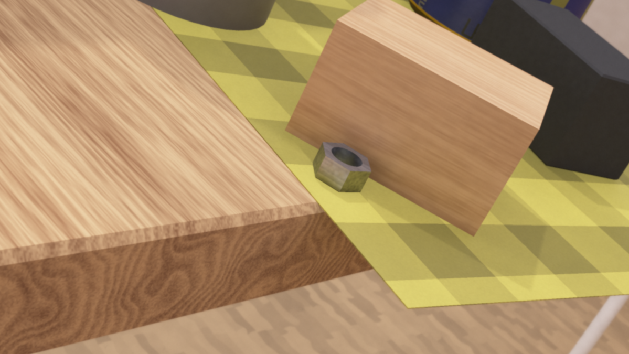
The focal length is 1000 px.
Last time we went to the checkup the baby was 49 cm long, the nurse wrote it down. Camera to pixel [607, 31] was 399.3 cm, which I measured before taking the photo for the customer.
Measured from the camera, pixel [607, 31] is 399.3 cm away.
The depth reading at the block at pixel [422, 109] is 24.9 cm.
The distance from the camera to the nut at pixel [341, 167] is 24.3 cm.
